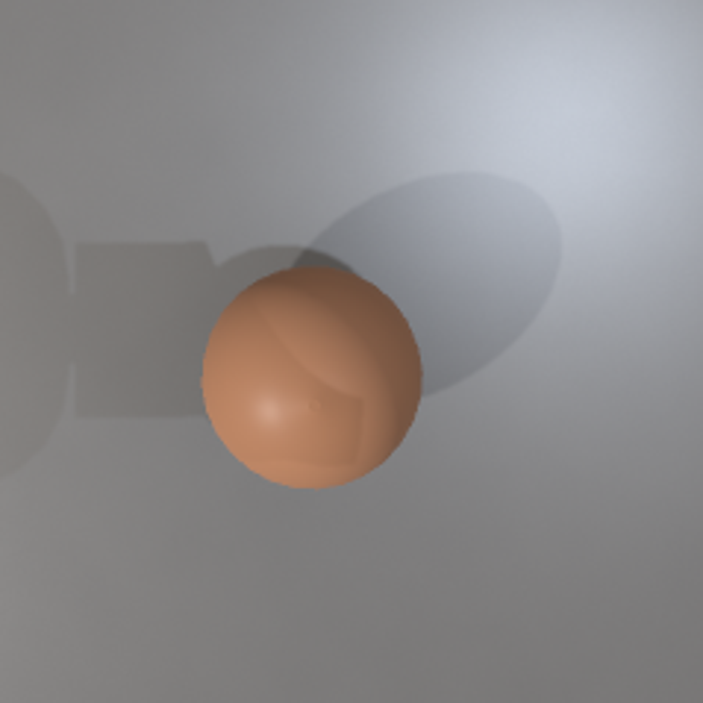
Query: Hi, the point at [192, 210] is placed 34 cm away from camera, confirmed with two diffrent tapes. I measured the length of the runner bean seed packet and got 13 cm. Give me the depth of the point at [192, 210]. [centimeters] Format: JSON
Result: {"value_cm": 34}
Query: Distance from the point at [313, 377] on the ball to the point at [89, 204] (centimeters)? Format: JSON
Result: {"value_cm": 7.8}
